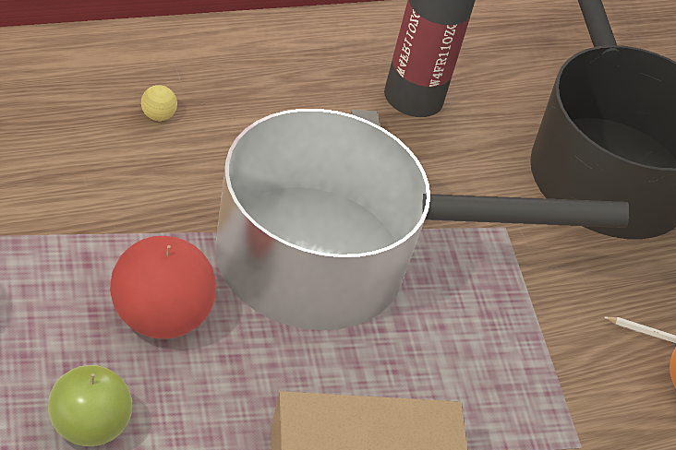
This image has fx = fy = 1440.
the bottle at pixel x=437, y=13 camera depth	1.31 meters
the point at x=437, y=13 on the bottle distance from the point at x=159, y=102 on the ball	0.26 meters
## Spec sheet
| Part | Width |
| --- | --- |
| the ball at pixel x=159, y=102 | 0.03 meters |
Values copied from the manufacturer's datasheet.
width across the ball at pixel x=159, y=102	0.03 meters
